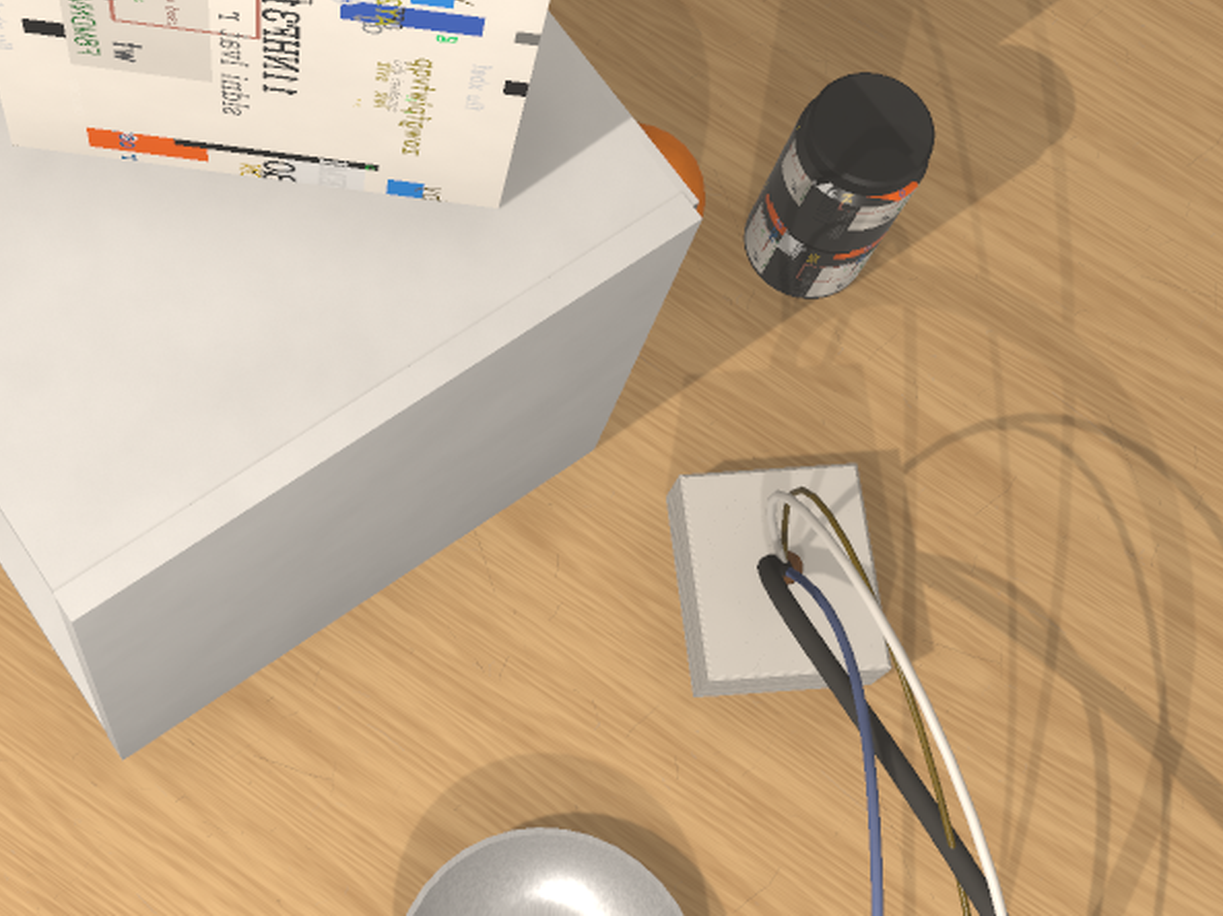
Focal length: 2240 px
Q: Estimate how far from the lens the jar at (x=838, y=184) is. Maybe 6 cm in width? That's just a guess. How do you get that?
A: Physical size ≈ 6.1 cm
Edges: (784, 150), (891, 221)
Apparent size = √((891 − 784)² + (221 − 150)²) = 128 px
Distance from the camera = focal length × physical size ÷ apparent size = 2240 × 6.1 ÷ 128 = 106.8 cm
